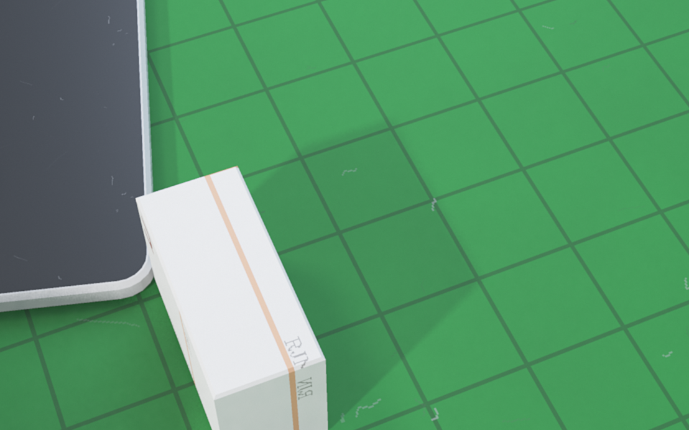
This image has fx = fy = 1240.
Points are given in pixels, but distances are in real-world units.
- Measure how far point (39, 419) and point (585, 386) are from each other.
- Somewhere around 15.4 centimetres.
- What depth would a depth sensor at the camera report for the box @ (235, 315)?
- The camera is 31.8 centimetres from the box @ (235, 315).
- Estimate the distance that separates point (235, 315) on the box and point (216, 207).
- Estimated: 3.5 centimetres.
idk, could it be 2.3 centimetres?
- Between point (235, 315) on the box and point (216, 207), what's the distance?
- Estimated: 3.5 centimetres.
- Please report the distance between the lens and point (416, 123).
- It's 40.9 centimetres away.
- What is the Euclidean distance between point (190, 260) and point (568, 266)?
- They're about 11.9 centimetres apart.
